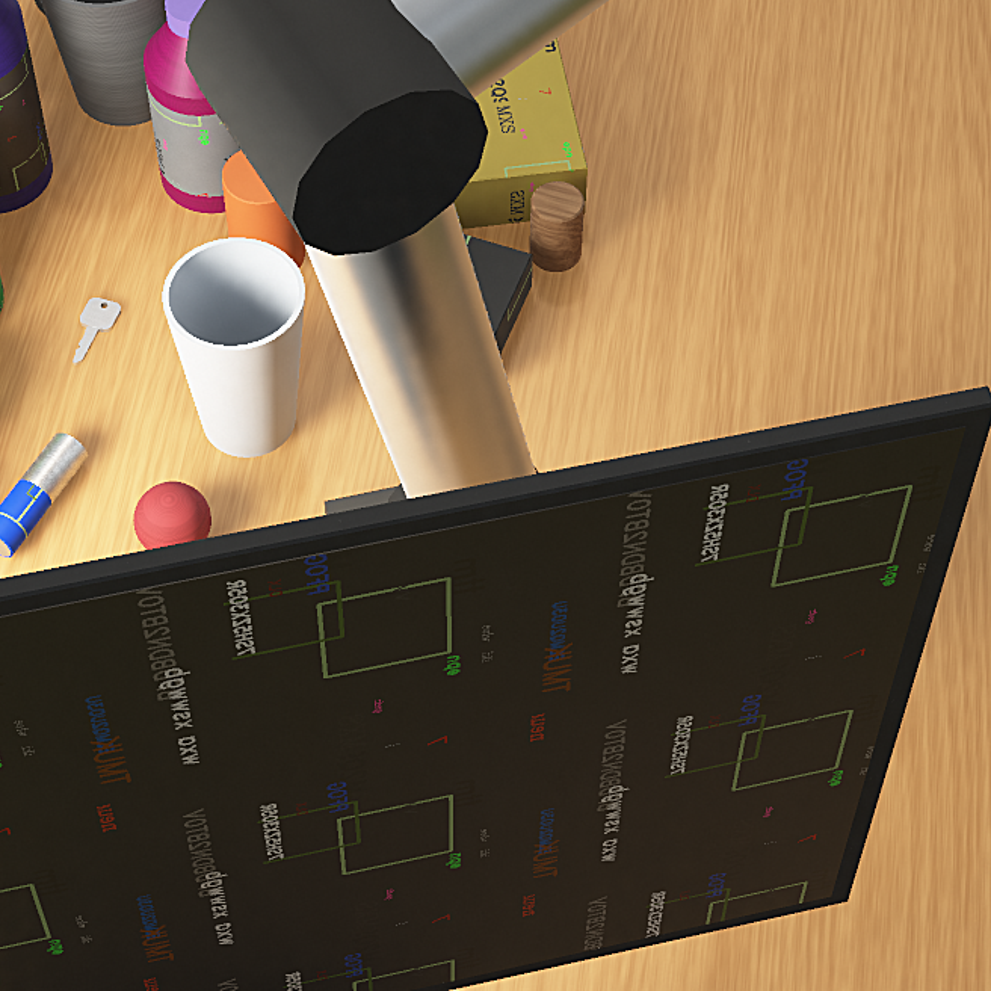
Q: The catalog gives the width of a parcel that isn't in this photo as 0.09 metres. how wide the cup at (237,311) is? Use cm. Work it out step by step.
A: Depth: about 125.8 cm
Edge pixels: (183, 366), (301, 326)
Span in pixels = sqrt((301 - 183)^2 + (366 - 326)^2) = 125 px
Focal length: about 2510 px
True span = depth * span in pixels / focal length = 125.8 * 125 / 2510 = 6.3 cm
